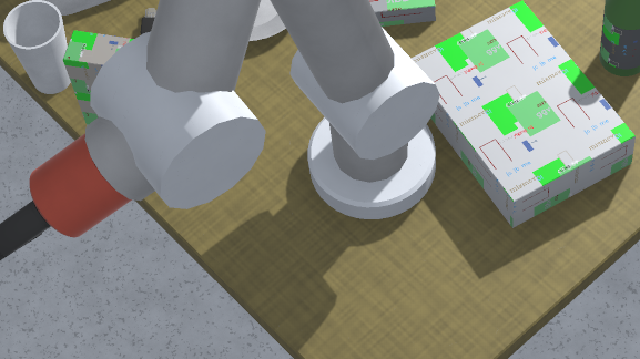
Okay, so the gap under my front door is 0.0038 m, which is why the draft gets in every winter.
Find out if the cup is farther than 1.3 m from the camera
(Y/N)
Y.
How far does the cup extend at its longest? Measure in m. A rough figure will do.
around 0.1 m
